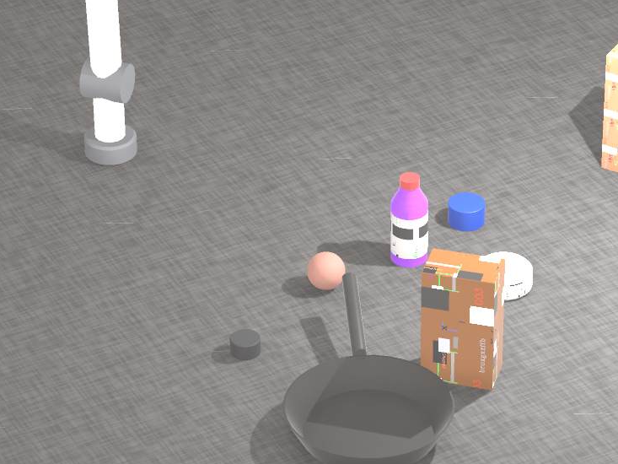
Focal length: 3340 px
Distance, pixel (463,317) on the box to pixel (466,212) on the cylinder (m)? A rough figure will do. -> 0.4 m
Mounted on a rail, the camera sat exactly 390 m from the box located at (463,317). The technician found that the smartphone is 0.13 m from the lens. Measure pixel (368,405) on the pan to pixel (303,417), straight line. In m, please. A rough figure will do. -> 0.1 m
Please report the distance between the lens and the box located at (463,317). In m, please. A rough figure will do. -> I think there's been a mix-up: it looks like 4.7 m, not 390 m.
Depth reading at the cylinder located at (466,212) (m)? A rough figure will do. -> 5.1 m
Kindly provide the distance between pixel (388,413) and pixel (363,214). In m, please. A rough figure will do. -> 0.5 m
